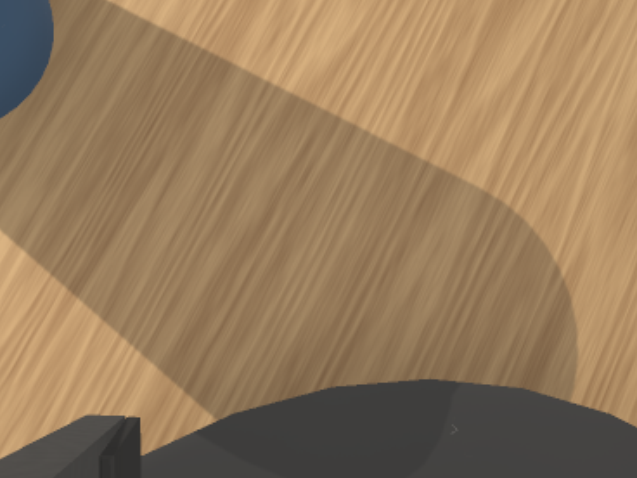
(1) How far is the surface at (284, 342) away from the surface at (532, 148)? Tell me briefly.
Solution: About 7.7 centimetres.
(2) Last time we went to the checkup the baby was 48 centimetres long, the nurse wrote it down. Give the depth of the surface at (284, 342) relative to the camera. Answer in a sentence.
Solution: The camera is 20.8 centimetres from the surface at (284, 342).
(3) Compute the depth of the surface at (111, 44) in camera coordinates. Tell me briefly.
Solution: About 21 centimetres from the camera.
